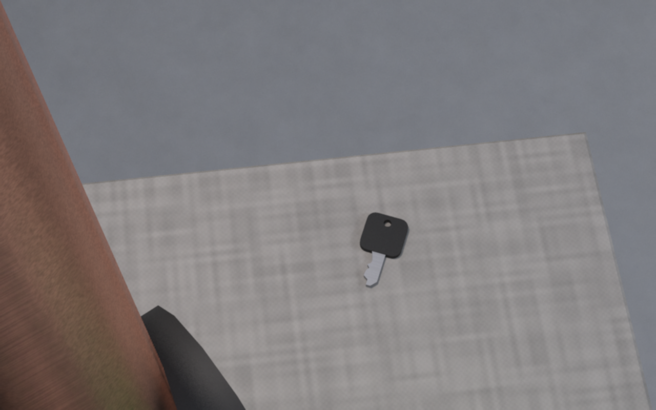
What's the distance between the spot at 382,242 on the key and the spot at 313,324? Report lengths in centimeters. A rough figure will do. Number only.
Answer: 6
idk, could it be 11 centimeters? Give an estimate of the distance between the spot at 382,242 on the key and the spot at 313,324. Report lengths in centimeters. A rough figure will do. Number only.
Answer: 6
